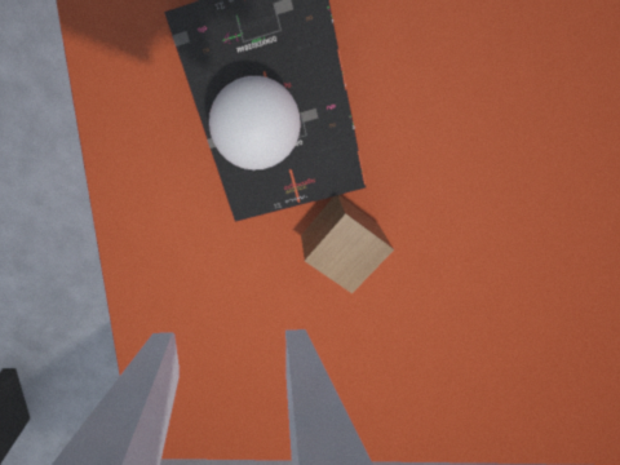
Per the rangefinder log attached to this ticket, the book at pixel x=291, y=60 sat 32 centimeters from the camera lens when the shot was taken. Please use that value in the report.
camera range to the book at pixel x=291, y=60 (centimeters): 32
